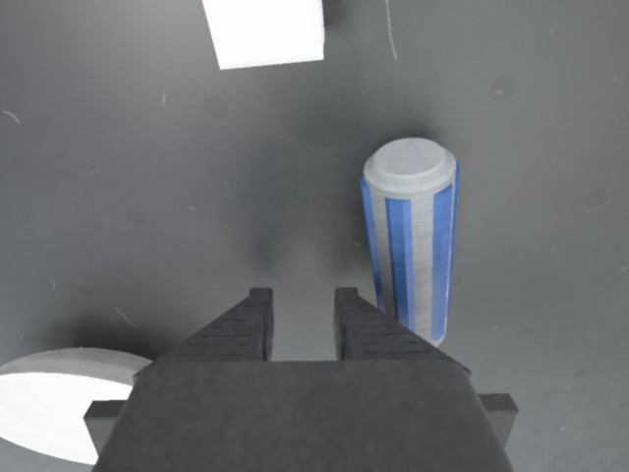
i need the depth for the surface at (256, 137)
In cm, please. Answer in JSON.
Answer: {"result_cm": 10.9}
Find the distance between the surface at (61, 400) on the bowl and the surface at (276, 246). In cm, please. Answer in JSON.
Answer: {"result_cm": 17.4}
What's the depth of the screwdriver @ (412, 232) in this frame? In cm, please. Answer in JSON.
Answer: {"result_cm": 10}
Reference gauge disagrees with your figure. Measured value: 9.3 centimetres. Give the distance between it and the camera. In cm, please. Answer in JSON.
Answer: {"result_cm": 9.3}
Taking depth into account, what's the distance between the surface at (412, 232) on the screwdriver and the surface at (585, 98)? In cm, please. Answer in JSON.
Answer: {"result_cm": 5.3}
